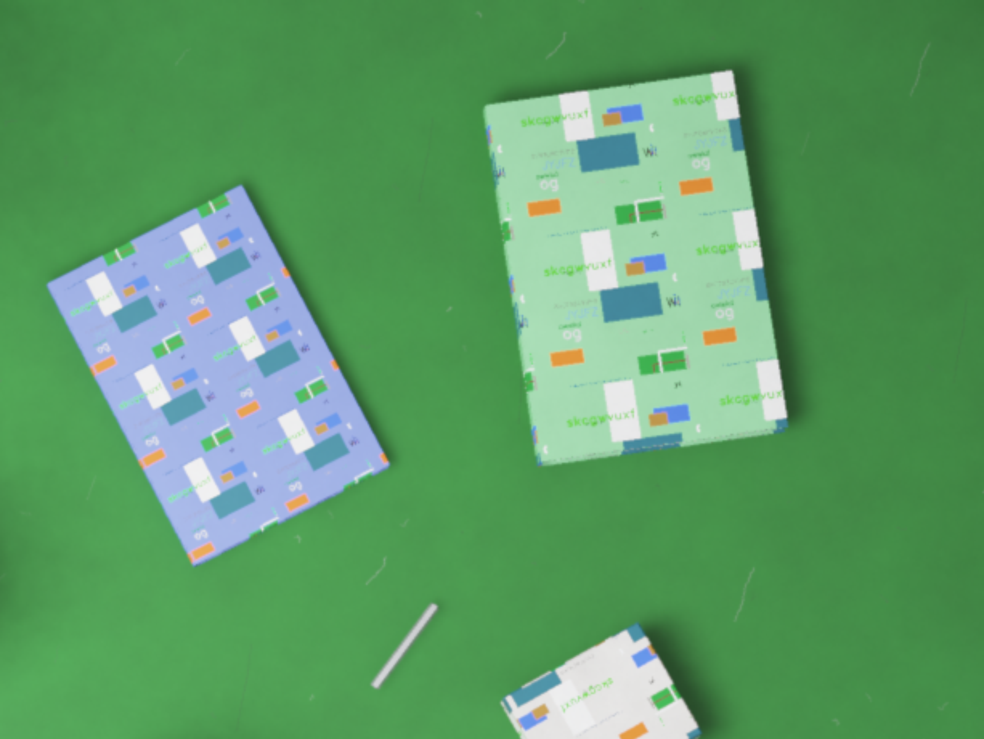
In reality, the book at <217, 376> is 0.4 feet wide.
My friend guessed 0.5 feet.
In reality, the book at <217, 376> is 0.4 feet wide.
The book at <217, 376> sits 10.5 feet from the camera.
